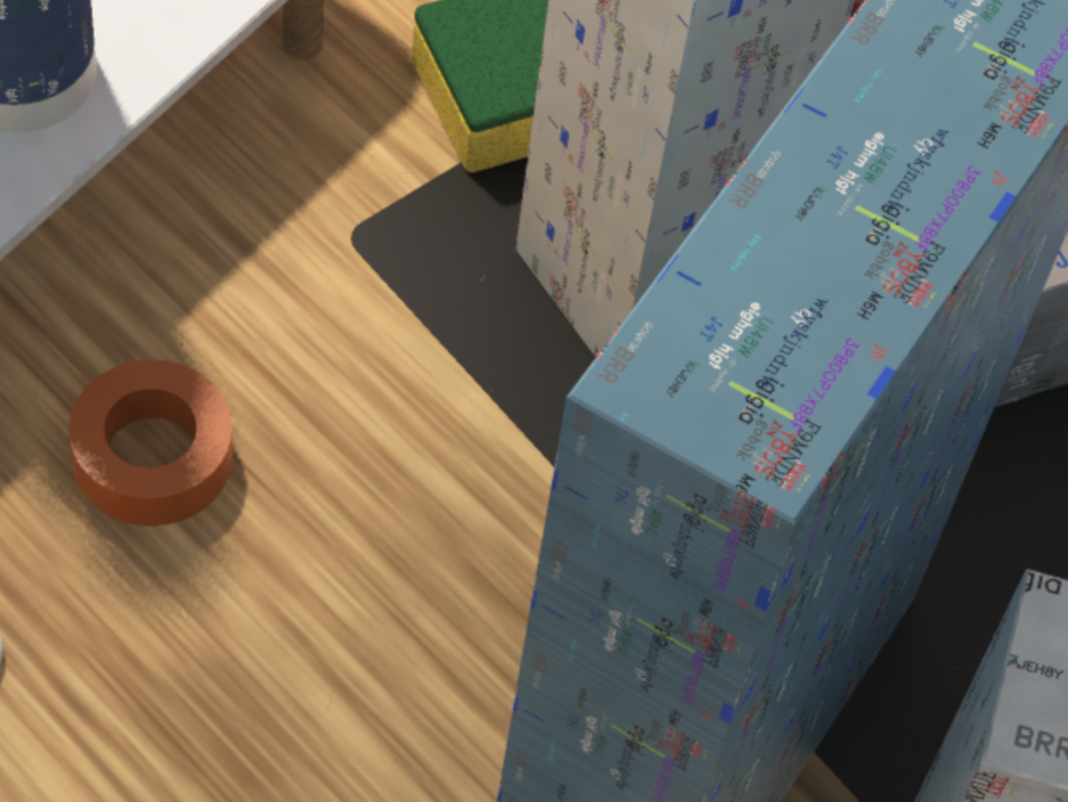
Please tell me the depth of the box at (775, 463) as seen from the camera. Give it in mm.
616 mm
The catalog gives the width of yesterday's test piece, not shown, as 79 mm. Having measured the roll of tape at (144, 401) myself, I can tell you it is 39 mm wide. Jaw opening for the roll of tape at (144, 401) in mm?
39 mm
